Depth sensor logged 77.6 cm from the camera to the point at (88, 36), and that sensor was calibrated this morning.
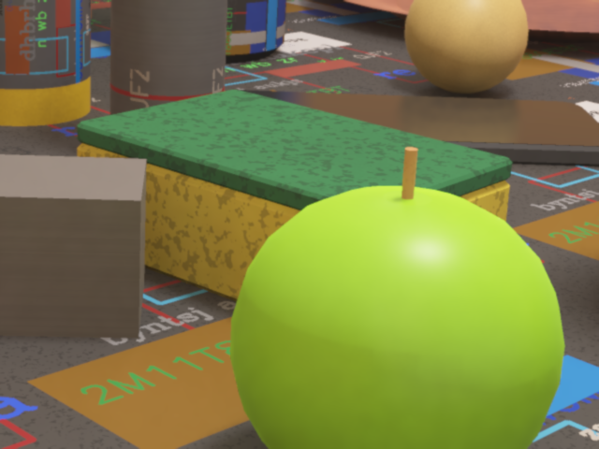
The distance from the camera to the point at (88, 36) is 77.6 cm.
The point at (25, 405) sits 43.9 cm from the camera.
